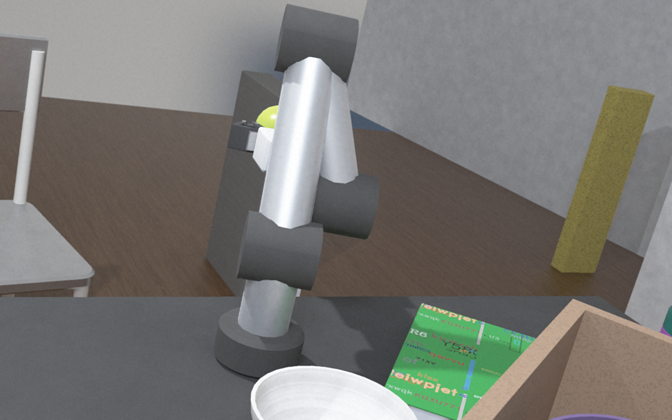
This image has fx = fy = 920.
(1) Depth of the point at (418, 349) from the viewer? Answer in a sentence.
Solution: The distance between the lens and the point at (418, 349) is 860 mm.
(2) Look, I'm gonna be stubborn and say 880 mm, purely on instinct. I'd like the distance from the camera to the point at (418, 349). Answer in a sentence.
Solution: In camera coordinates, the point at (418, 349) has a depth of 860 mm.
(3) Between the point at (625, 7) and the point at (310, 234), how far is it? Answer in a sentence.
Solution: Measured in 3D, the distance from the point at (310, 234) to the point at (625, 7) is 4127 mm.
